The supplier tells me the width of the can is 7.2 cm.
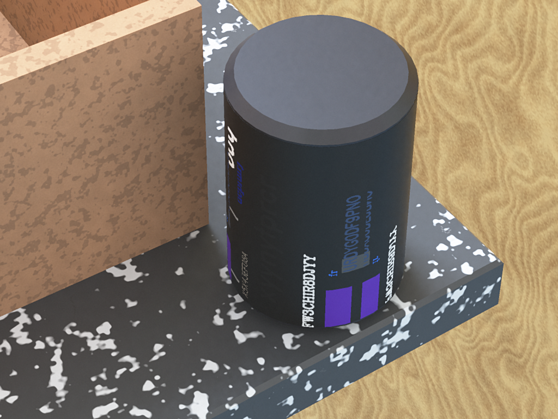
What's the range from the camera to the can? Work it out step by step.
Physical size = 7.2 cm, as given
Edge pixels: (225, 171), (411, 171)
Size in the image = 411 - 225 = 186 px
Focal length ~ 1780 px
Depth = focal length * physical size / size in the image = 1780 * 7.2 / 186 = 68.9 cm
